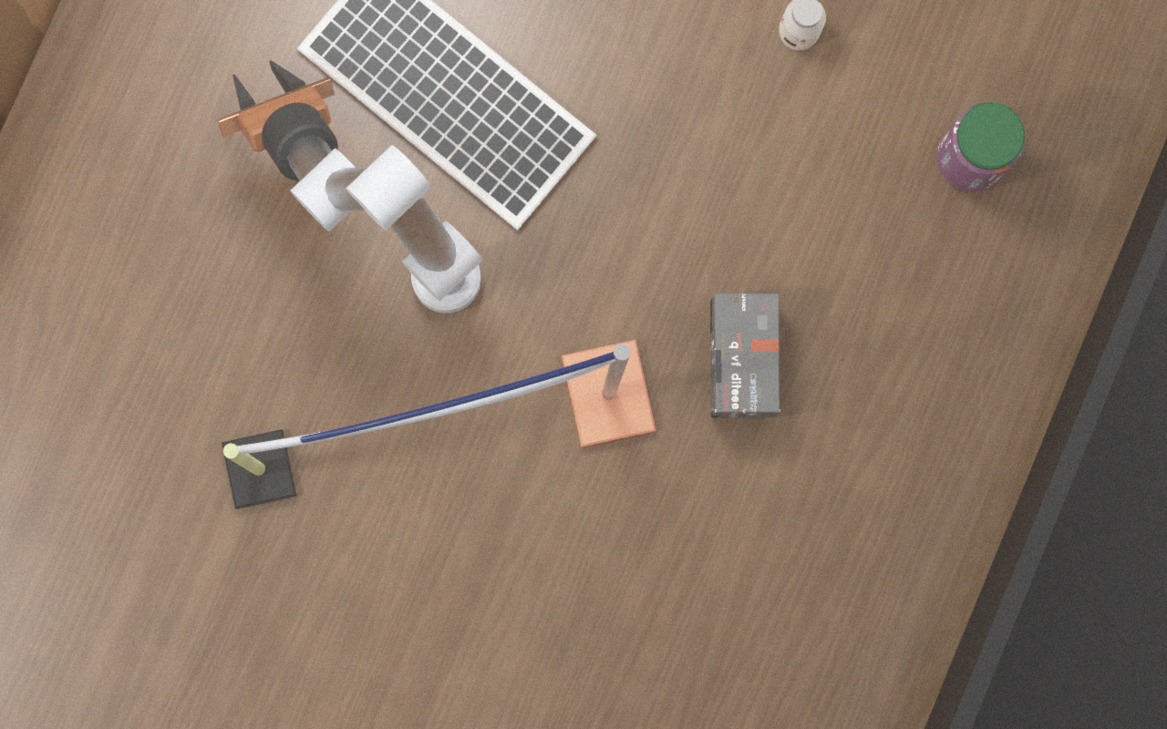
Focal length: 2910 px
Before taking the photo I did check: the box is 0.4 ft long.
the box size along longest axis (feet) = 0.4
